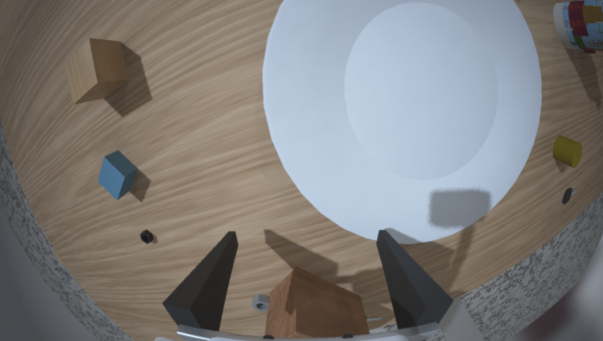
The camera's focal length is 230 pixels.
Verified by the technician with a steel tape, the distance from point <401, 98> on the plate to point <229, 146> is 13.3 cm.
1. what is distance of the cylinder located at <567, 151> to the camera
14.2 cm
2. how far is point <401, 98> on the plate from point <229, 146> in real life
13.3 cm
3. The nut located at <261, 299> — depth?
22.3 cm
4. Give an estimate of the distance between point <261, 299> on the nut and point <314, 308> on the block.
7.5 cm
